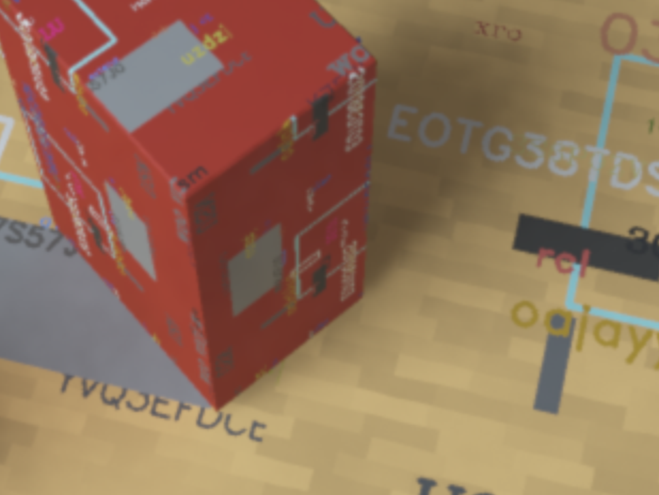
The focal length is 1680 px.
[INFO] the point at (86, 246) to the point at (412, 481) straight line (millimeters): 139
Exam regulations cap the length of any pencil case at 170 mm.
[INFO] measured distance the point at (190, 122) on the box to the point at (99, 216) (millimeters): 102
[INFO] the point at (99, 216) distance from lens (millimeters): 539
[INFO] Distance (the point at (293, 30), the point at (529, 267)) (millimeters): 180
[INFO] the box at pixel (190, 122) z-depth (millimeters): 447
